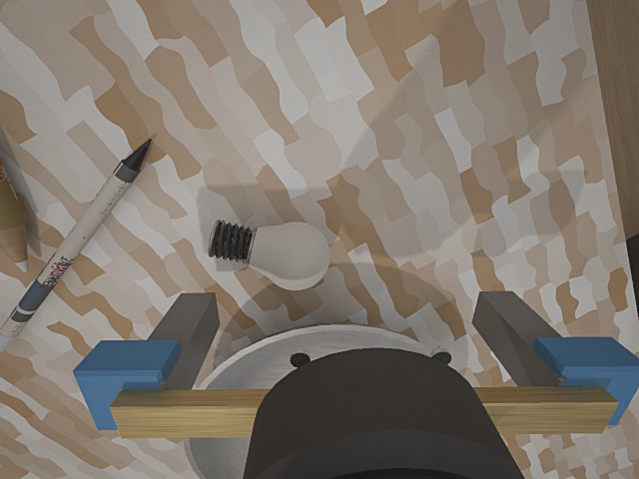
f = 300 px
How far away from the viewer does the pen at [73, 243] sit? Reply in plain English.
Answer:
That's 131 mm.
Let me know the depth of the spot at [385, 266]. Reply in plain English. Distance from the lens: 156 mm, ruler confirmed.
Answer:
That's 156 mm.
